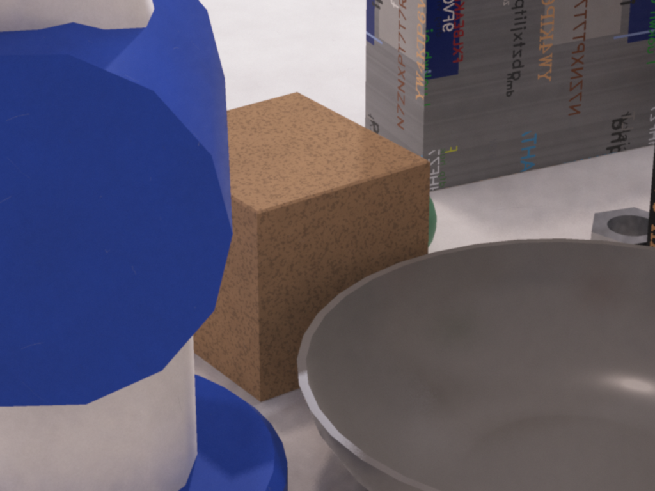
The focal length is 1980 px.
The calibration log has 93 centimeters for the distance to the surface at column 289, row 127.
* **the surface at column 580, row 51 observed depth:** 110 centimeters.
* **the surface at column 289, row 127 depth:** 93 centimeters.
